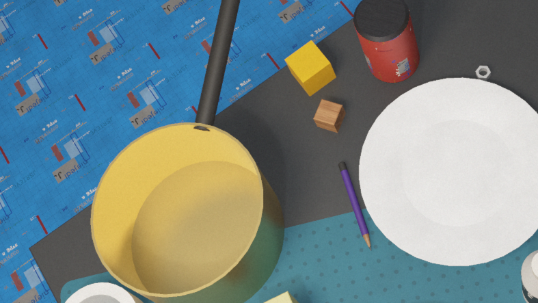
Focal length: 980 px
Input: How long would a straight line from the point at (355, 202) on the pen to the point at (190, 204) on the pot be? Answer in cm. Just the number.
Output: 20.6
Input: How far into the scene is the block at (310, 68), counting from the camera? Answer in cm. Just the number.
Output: 121.3
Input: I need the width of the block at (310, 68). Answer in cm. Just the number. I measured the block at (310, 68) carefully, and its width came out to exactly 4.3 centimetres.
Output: 4.3
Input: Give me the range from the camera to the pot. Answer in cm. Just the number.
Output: 117
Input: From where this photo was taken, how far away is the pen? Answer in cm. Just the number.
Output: 112.5
